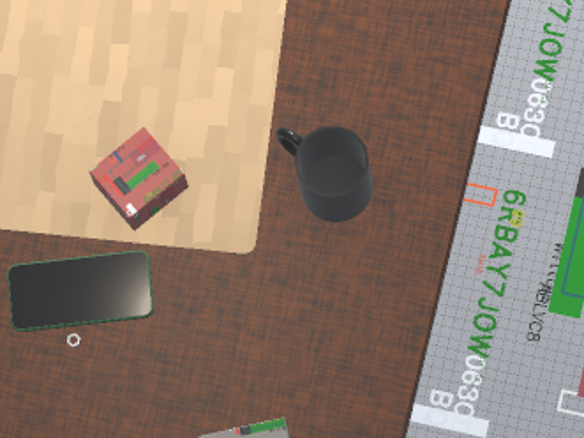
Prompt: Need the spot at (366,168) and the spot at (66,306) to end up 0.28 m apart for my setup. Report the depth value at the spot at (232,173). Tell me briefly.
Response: 4.15 m from the camera.

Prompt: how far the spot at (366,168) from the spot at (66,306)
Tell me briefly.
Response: It's about 0.34 m.

